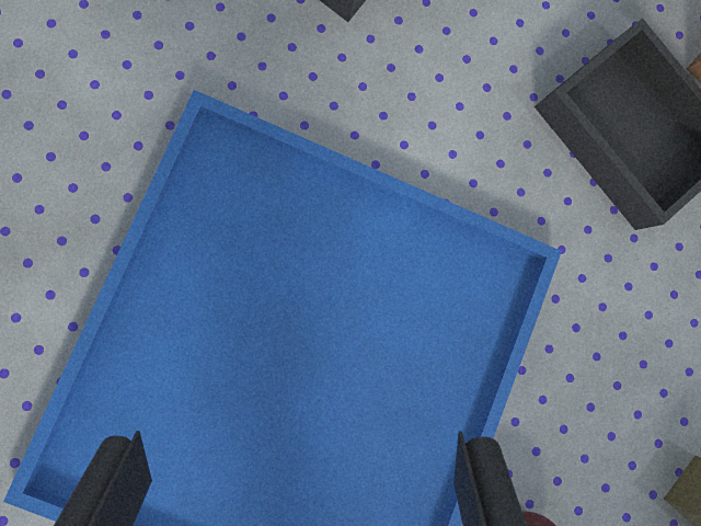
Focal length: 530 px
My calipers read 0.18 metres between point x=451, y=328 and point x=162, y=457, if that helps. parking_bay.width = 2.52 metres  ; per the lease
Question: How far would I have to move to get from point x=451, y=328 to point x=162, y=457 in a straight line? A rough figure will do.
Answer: 0.18 metres

